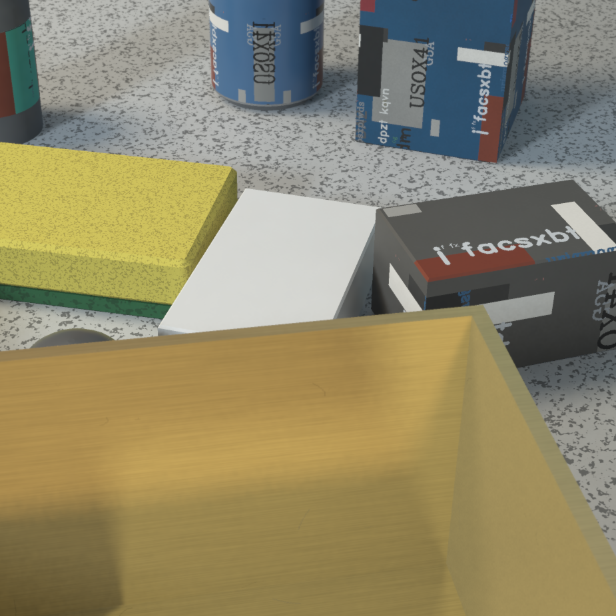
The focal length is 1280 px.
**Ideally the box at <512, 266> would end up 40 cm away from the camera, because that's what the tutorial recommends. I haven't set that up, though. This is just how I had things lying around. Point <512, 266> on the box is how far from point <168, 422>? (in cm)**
14.6

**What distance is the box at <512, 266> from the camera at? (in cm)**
40.6

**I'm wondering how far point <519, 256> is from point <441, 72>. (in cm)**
15.1

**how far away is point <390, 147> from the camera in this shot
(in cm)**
56.4

